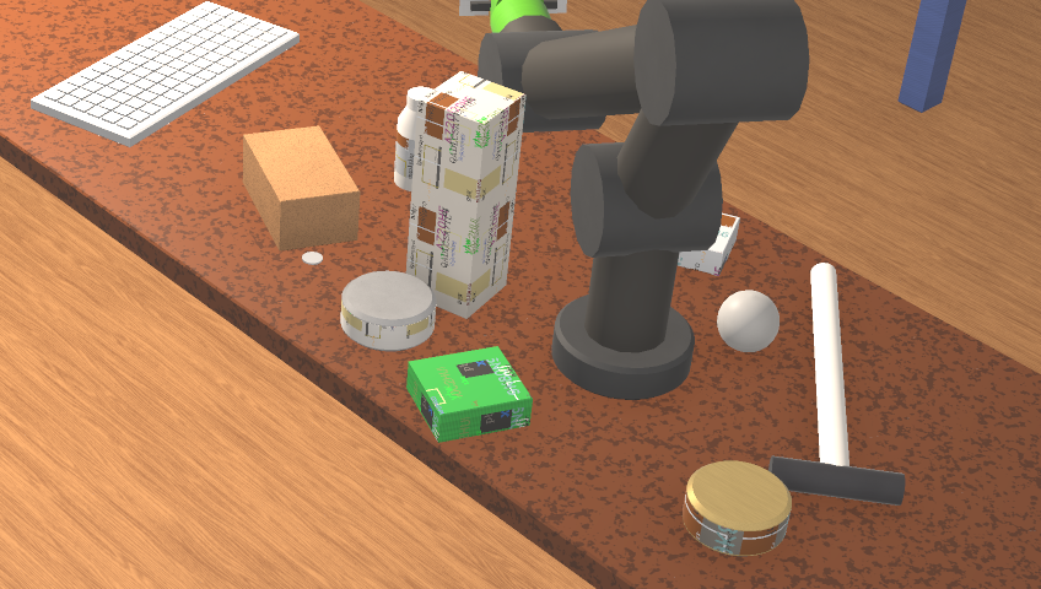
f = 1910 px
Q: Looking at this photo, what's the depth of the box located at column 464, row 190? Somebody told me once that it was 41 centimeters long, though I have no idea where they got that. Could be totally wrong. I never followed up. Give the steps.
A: True size: about 21.7 cm
Opposite edges: (449, 310), (474, 76)
Size in pixels = sqrt((474 - 449)^2 + (310 - 76)^2) = 235 px
Distance = focal length * true size / size in pixels = 1910 * 21.7 / 235 = 176.4 cm
